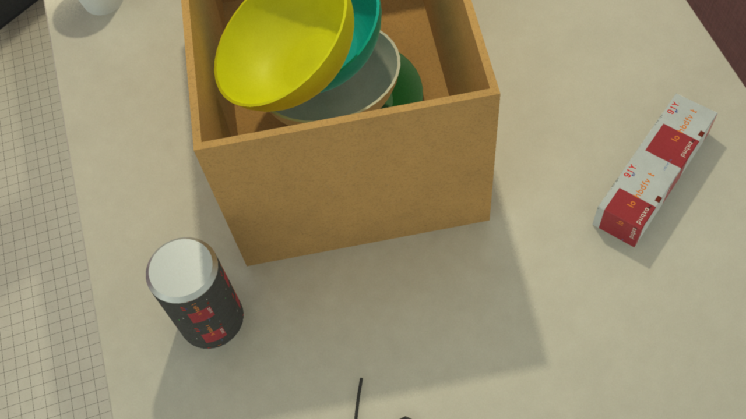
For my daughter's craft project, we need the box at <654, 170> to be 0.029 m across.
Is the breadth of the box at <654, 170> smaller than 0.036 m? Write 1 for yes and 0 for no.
0
